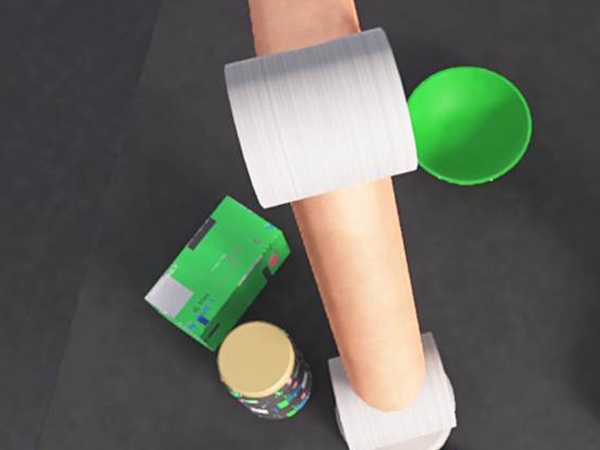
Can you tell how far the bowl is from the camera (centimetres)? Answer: Along the camera's viewing axis, the bowl is 108.2 cm out.
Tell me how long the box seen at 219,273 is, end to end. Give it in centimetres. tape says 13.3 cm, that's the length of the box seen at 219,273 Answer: The longest visible dimension of the box seen at 219,273 is 13.3 cm.
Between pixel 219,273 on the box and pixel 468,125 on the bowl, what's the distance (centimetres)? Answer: Pixel 219,273 on the box and pixel 468,125 on the bowl are 32.2 cm apart.
